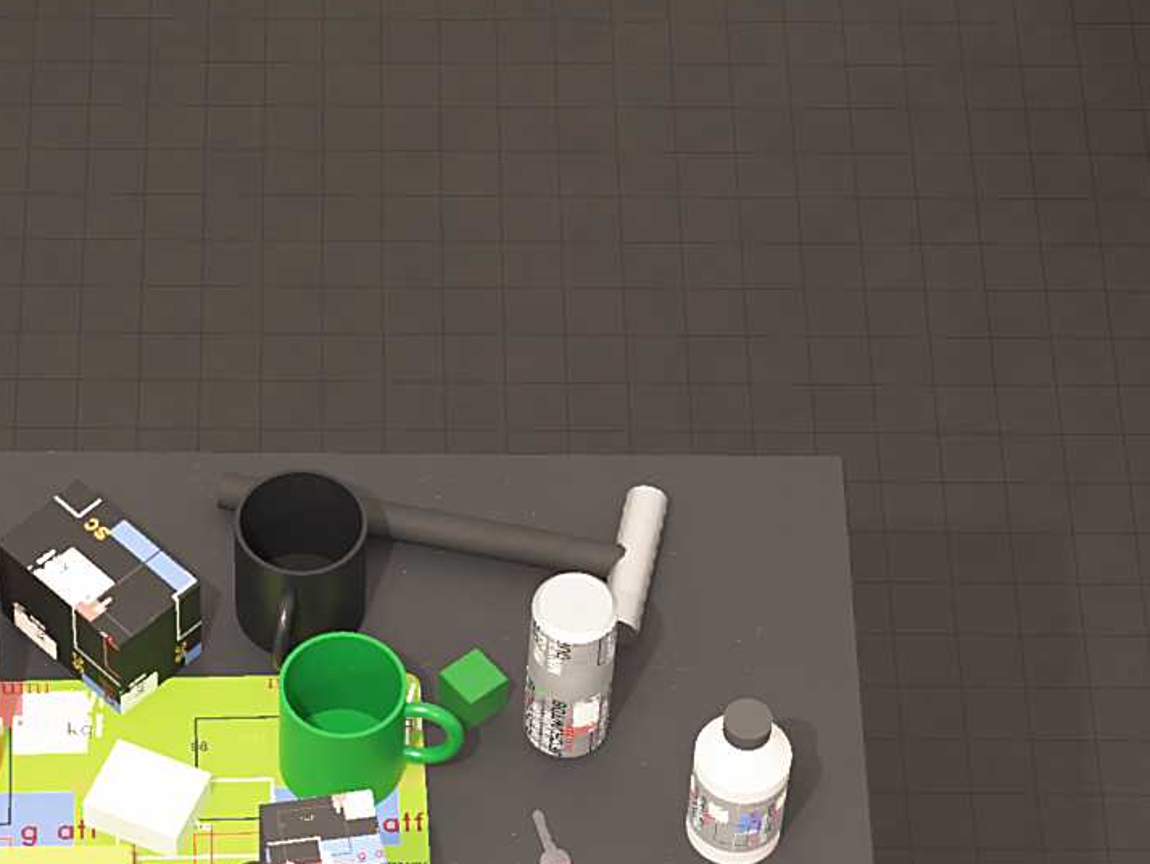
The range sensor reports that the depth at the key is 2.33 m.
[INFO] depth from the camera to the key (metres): 2.33
